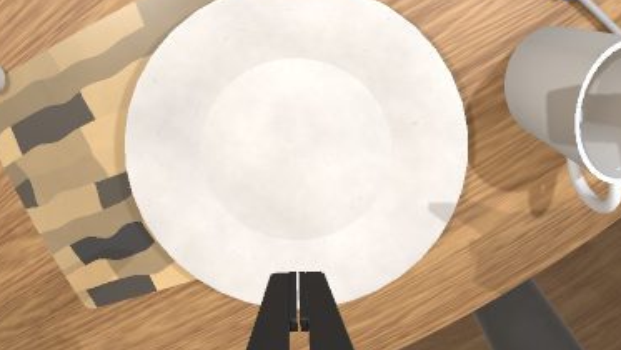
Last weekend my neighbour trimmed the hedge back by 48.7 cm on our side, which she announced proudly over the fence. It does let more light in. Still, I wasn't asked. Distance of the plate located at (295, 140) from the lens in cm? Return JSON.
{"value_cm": 31.2}

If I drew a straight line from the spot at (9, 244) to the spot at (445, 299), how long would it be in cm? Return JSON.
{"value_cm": 37.5}

